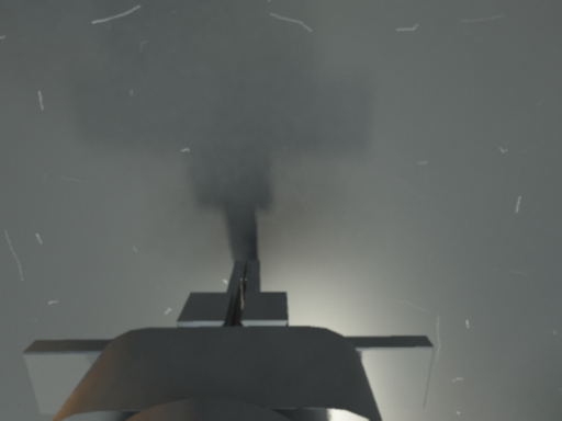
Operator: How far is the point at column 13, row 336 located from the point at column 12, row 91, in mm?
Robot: Straight line: 125 millimetres.
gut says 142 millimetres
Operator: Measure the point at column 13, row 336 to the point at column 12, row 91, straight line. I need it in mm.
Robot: Around 125 millimetres, point to point.
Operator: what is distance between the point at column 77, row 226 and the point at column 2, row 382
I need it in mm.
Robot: Just about 107 millimetres.
